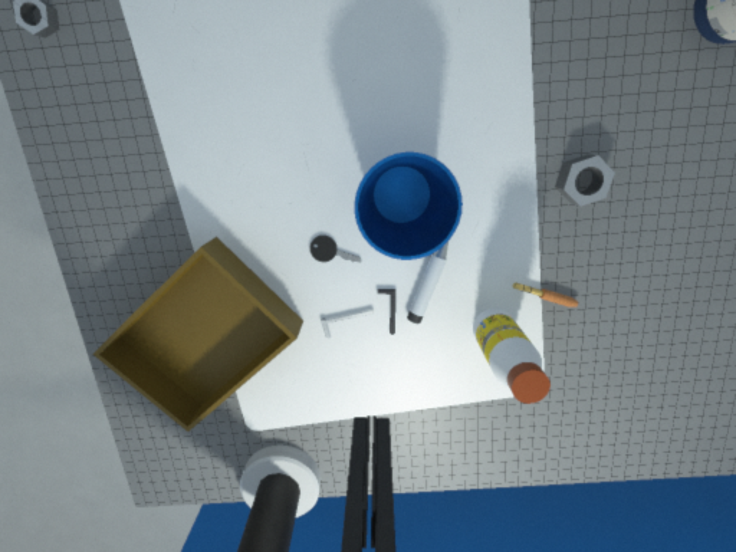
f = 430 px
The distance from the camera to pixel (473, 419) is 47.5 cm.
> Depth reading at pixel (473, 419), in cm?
47.5 cm
